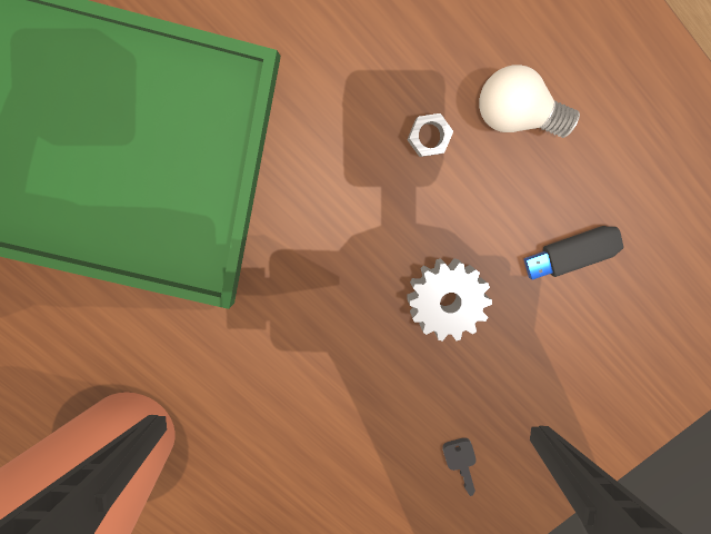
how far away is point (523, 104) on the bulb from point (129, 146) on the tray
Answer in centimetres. Estimated: 19.7 cm.
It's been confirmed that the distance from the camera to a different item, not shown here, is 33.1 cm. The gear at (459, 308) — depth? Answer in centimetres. It's about 22.4 cm away.
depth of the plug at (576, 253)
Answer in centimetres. Roughly 22.1 cm from the viewpoint.
